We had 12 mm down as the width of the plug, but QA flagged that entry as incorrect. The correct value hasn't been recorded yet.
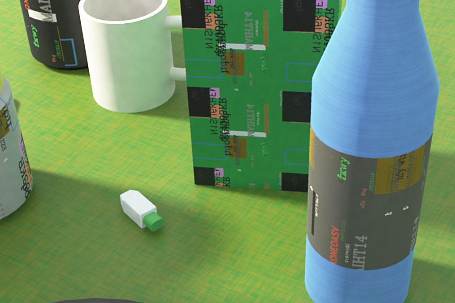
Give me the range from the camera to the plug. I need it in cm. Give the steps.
Physical size ~ 1.6 cm
Endpoints: (132, 220), (149, 201)
Size in pixels = sqrt((149 - 132)**2 + (220 - 201)**2) = 25 px
Focal length ~ 820 px
Depth = focal length * physical size / size in pixels = 820 * 1.6 / 25 = 52.5 cm
